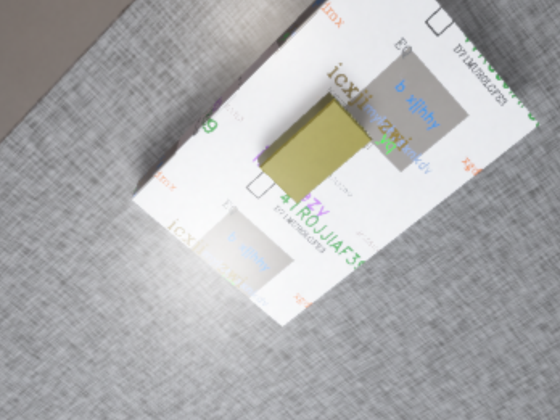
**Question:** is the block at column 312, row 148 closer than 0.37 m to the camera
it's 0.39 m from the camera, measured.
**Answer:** Nope

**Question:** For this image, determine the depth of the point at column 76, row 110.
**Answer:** 0.424 m from the camera.

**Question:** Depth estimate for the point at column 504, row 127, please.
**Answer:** The camera is 0.421 m from the point at column 504, row 127.

